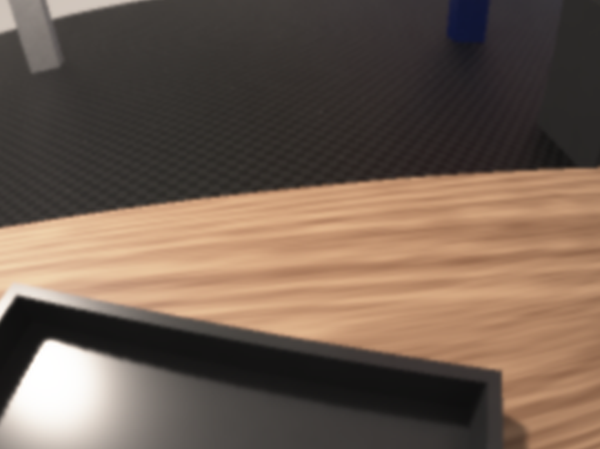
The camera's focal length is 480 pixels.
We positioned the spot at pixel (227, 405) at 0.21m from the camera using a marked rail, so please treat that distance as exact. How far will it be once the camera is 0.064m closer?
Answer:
0.146m.
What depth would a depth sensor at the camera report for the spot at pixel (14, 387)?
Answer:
0.207m.
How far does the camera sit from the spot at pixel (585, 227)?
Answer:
0.322m.
